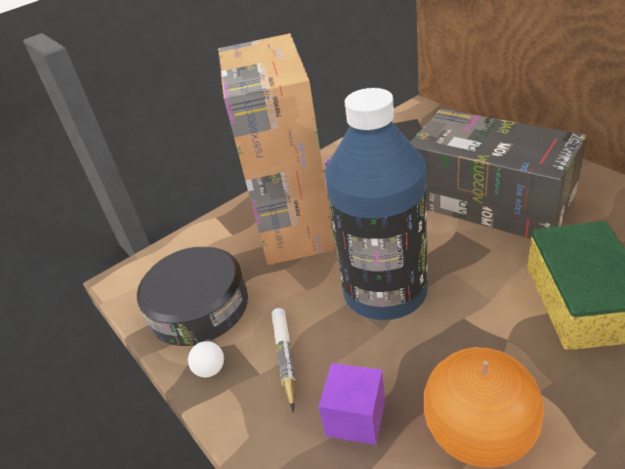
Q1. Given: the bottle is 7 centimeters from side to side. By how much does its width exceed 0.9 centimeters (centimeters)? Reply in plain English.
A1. Going by the figure you gave, it's 6.1 centimeters.

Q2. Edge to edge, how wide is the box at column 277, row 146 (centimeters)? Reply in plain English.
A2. The span of the box at column 277, row 146 from edge to edge is 6.4 centimeters.

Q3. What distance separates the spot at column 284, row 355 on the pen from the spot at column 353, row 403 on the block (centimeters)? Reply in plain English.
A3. The Euclidean distance from the spot at column 284, row 355 on the pen to the spot at column 353, row 403 on the block measures 8.6 centimeters.

